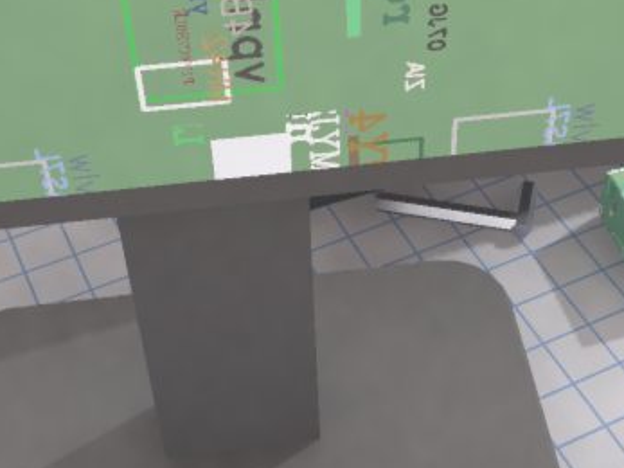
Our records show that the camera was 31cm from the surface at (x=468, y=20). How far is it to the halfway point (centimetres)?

15.5cm

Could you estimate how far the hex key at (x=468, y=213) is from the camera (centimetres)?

~53.1cm

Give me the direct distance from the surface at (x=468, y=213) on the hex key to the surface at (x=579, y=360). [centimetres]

~8.2cm

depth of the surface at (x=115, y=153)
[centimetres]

~32.9cm

